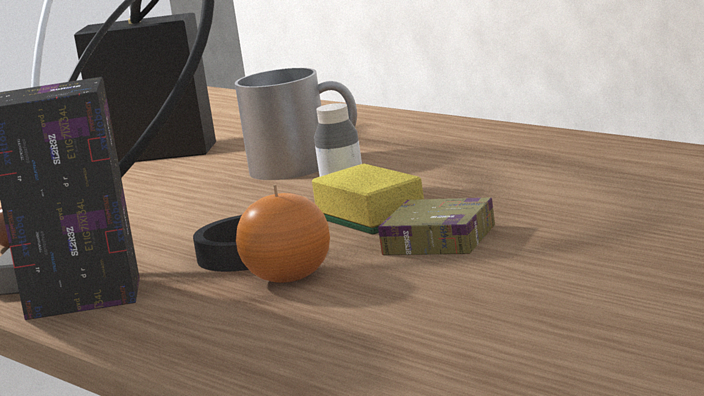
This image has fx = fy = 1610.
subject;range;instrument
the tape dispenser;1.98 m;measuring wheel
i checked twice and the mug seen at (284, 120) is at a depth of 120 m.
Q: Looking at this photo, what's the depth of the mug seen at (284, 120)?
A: About 1.67 m, going by the photo. Is 120 m a typo?
